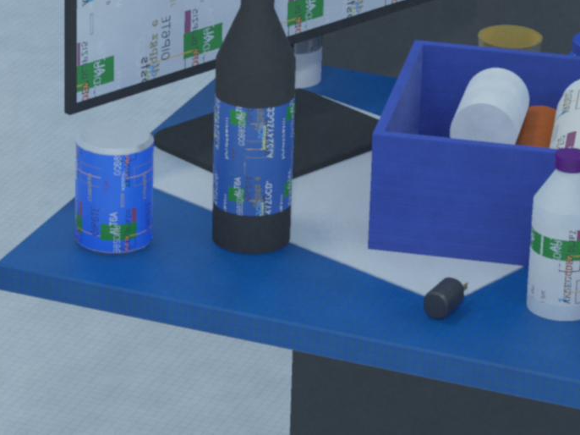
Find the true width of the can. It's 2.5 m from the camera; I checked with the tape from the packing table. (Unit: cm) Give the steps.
Distance from the camera ≈ 250.0 cm, as given
Endpoints: (75, 188), (152, 188)
Size in the image = 152 - 75 = 77 px
Focal length ≈ 2910 px
True size = distance from the camera × size in the image / focal length = 250.0 × 77 / 2910 = 6.6 cm
